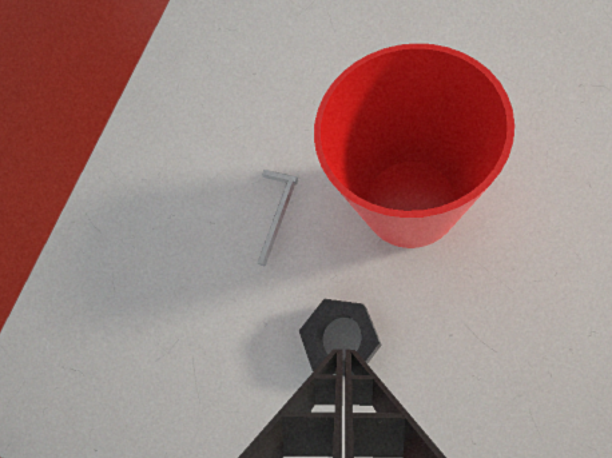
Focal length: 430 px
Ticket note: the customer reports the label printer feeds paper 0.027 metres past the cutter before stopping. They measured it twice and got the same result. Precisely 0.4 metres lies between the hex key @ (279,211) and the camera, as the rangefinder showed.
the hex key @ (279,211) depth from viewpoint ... 0.4 metres.
